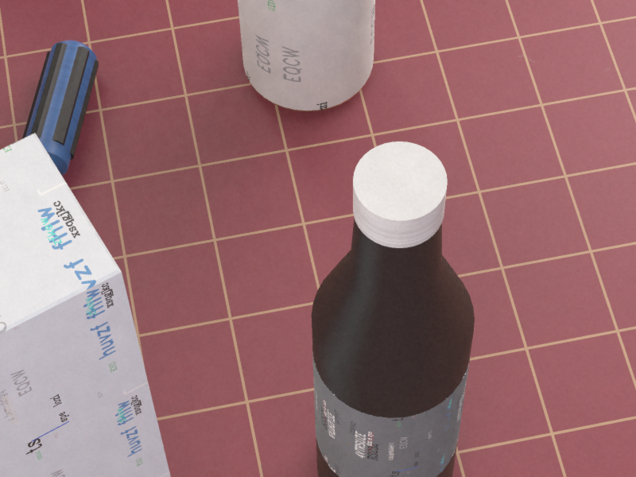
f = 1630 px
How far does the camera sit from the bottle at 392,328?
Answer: approximately 57 centimetres
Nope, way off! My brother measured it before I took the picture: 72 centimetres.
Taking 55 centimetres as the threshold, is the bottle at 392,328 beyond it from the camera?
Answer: yes
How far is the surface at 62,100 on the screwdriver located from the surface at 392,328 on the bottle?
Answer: approximately 37 centimetres
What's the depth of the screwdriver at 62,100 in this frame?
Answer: approximately 101 centimetres
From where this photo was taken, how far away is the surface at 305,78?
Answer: approximately 100 centimetres
